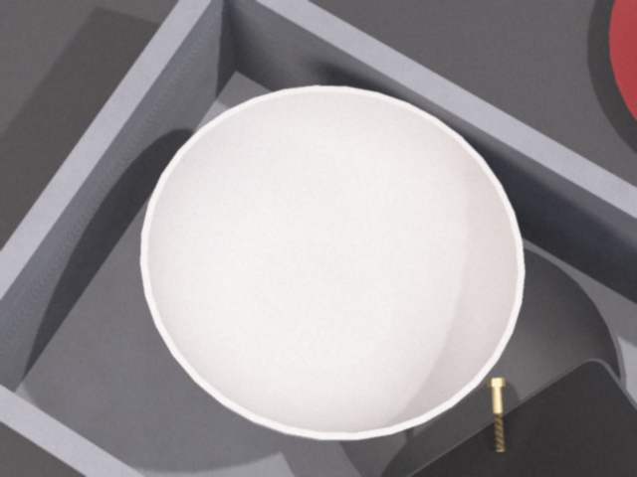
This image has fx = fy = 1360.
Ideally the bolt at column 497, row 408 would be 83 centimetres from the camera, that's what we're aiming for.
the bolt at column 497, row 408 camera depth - 68 centimetres
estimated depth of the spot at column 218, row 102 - 81 centimetres
